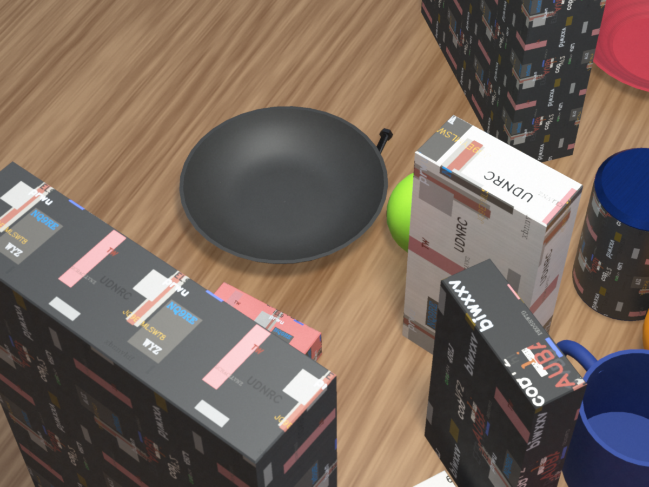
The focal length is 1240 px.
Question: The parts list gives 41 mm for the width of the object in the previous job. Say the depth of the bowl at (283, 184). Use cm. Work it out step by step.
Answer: Actual size ≈ 15.7 cm
Endpoints: (179, 185), (388, 185)
Apparent size = 388 − 179 = 209 px
Distance = focal length × actual size / apparent size = 1240 × 15.7 / 209 = 93.1 cm
